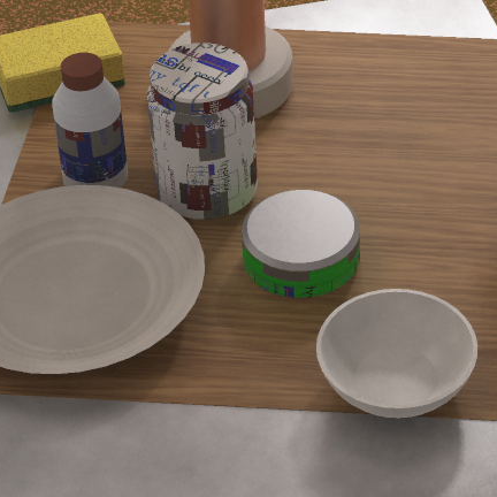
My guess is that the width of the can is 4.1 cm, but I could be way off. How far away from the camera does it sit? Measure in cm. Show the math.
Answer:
True span ≈ 8.2 cm
Edges: (243, 244), (359, 244)
Span in pixels = 359 - 243 = 116 px
Focal length ≈ 1670 px
Depth = focal length × true span / span in pixels = 1670 × 8.2 / 116 = 118.1 cm
